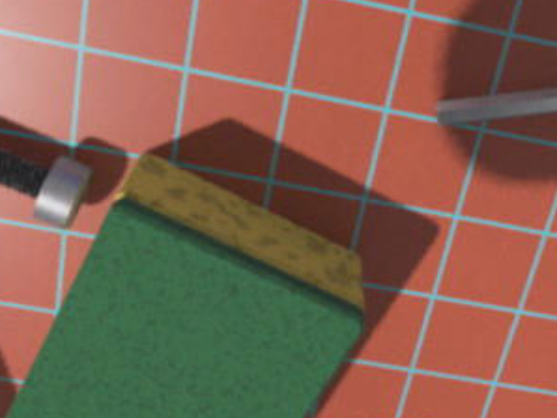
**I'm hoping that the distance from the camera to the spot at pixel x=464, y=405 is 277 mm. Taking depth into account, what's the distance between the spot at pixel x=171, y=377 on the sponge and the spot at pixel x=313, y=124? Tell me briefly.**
64 mm

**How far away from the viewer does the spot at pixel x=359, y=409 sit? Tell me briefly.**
About 233 mm from the camera.

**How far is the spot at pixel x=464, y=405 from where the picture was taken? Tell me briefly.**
Somewhere near 231 mm.

